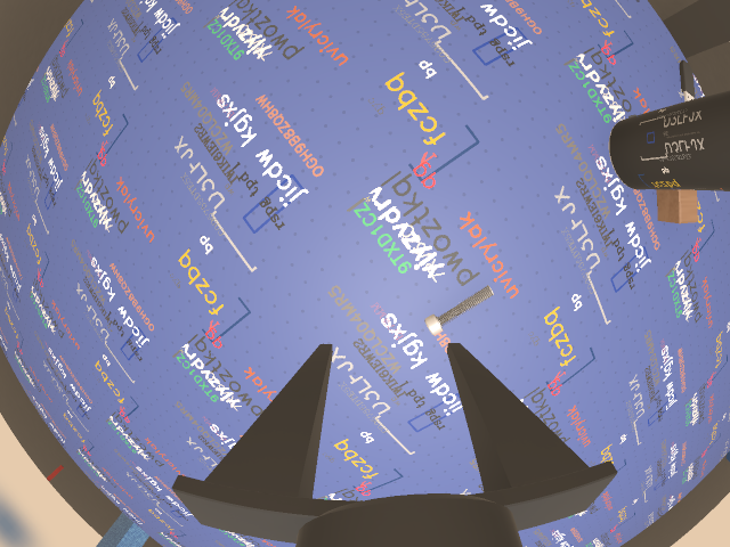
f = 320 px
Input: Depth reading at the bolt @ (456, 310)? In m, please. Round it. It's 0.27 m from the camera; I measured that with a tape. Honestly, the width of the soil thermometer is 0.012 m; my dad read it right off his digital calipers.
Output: 0.27 m
